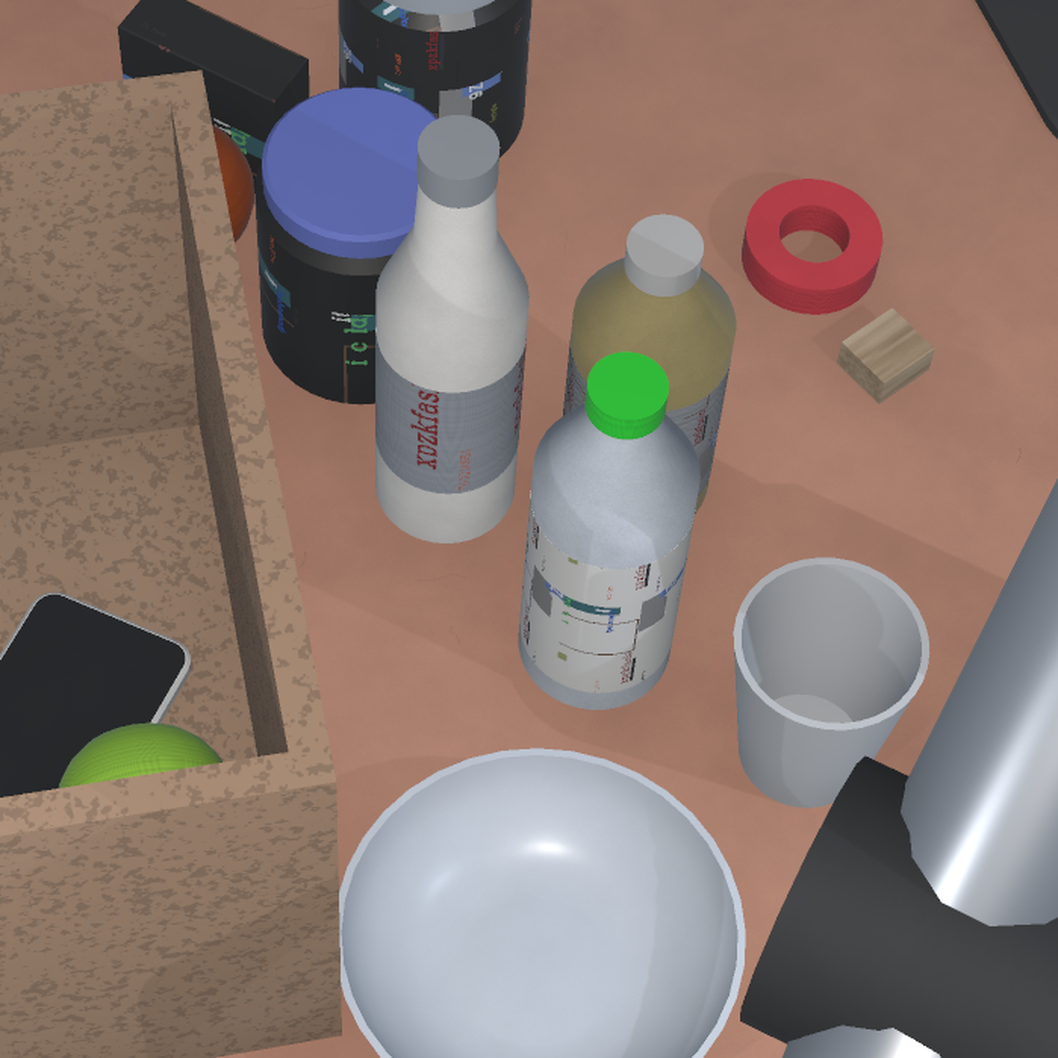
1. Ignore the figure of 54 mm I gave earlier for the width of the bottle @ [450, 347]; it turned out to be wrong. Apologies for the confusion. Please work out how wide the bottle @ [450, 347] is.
58 mm
